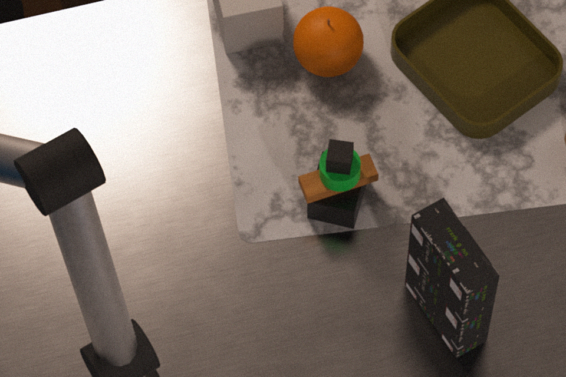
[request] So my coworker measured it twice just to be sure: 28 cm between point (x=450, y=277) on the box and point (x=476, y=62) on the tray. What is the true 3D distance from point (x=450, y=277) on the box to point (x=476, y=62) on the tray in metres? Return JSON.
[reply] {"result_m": 0.28}
